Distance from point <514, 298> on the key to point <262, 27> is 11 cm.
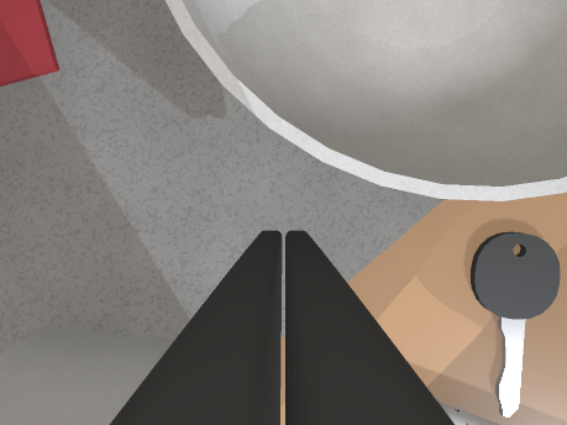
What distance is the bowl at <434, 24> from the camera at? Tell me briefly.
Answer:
The camera is 12.6 cm from the bowl at <434, 24>.
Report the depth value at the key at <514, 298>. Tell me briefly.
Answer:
13.5 cm from the camera.
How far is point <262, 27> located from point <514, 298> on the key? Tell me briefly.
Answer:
It's 11 cm, as stated.
